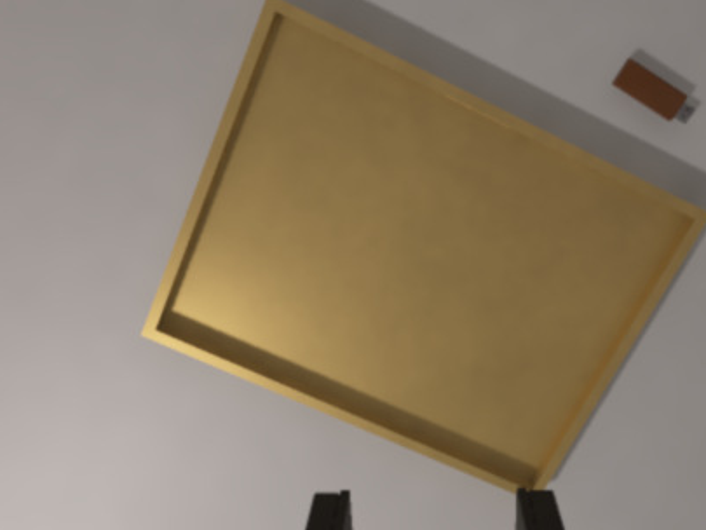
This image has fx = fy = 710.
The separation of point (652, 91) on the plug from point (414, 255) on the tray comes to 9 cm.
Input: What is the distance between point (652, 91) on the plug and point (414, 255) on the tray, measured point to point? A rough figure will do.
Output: 9 cm
